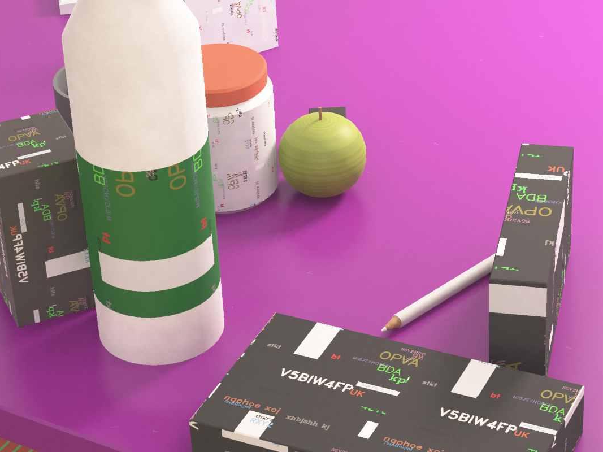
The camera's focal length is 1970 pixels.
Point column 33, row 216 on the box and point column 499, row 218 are 36 centimetres apart.
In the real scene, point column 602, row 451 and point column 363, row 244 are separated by 29 centimetres, point to point.
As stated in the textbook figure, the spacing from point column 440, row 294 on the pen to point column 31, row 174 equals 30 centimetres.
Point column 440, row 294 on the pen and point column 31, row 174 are 30 centimetres apart.
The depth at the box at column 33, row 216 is 136 centimetres.
